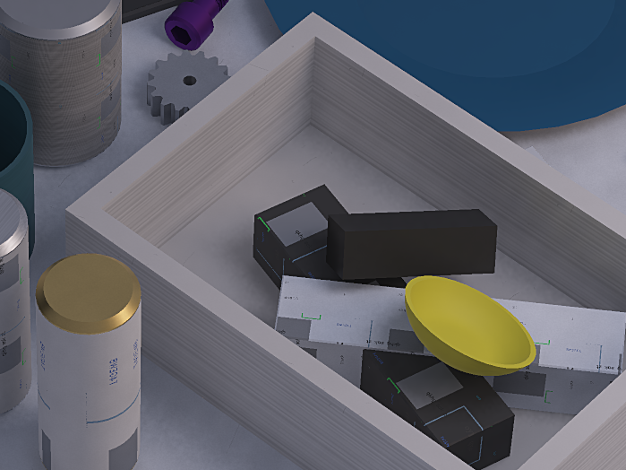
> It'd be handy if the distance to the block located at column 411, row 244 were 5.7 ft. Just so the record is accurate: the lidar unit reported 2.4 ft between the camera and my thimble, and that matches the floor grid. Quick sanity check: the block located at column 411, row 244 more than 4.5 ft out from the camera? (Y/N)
Y
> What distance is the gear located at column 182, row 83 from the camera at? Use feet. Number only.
7.4
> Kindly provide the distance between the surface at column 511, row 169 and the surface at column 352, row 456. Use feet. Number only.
0.6
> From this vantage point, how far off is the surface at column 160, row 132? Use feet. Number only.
7.4
